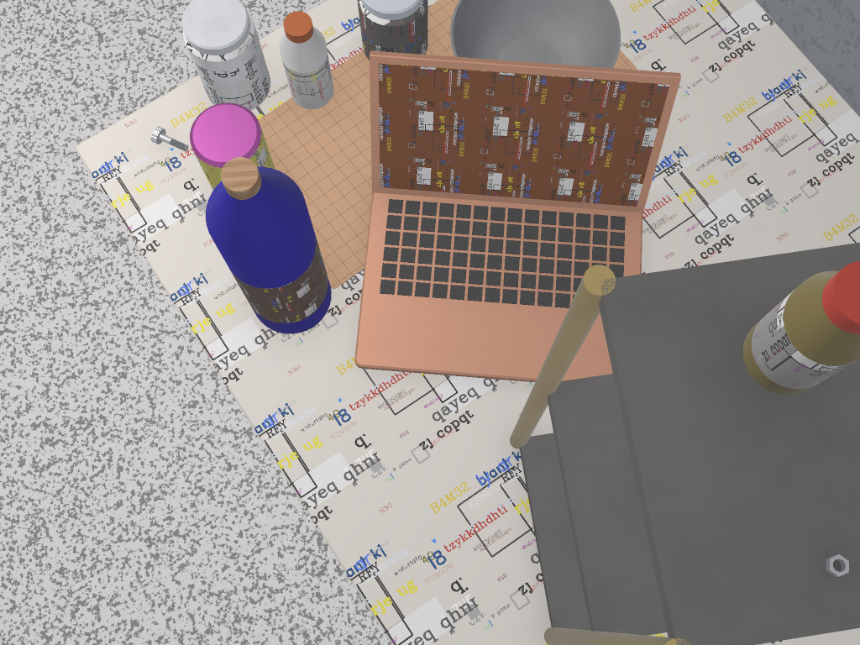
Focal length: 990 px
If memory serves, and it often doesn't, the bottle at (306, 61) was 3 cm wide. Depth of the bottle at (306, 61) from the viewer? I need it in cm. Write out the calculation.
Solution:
True span: about 4.8 cm
Opposite edges: (284, 65), (327, 54)
Span in the image = sqrt((327 - 284)^2 + (65 - 54)^2) = 44 px
Depth = focal length * true span / span in the image = 990 * 4.8 / 44 = 108.0 cm
